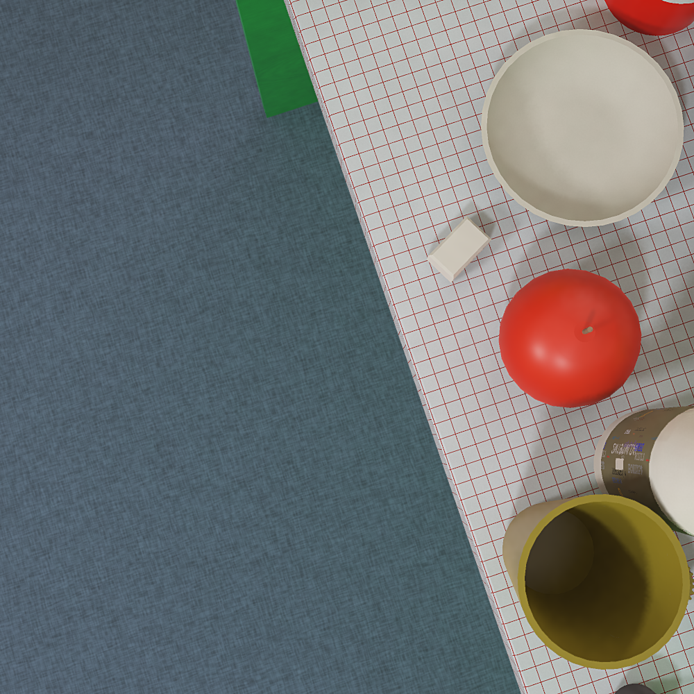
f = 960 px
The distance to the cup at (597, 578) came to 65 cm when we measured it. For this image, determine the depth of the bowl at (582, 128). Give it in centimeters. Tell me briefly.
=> It's 69.7 cm away.
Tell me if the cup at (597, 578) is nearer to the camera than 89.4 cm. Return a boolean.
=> true
